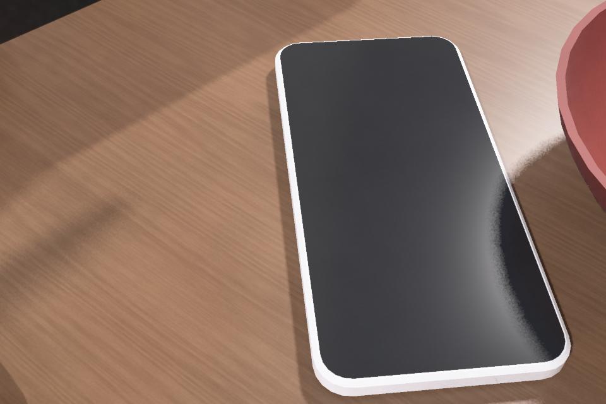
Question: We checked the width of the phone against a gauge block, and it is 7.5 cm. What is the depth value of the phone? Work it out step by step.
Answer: Physical size = 7.5 cm (from the question)
Endpoints: (295, 227), (516, 199)
Size in the image = sqrt((516 - 295)^2 + (227 - 199)^2) = 223 px
Focal length ≈ 770 px
Depth = focal length * physical size / size in the image = 770 * 7.5 / 223 = 25.9 cm
